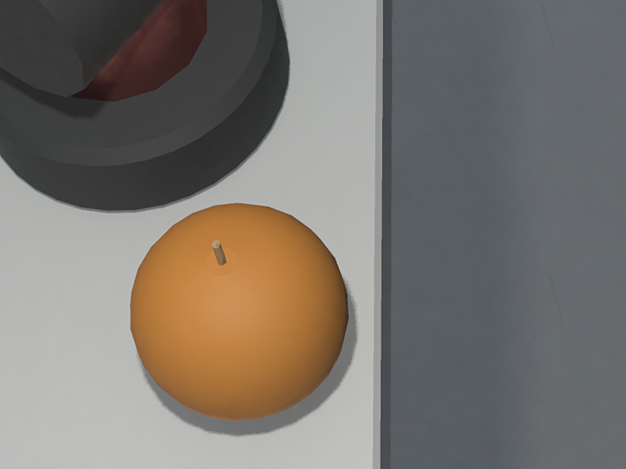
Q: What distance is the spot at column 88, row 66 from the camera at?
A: Approximately 0.771m.
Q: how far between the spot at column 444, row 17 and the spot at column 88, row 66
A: Around 1.211m, point to point.
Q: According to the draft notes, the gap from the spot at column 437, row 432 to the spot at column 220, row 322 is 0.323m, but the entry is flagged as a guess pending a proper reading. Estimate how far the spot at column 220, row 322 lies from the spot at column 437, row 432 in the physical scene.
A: About 1.045m, straight-line.
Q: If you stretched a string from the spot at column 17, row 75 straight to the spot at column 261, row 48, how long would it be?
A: 0.079m
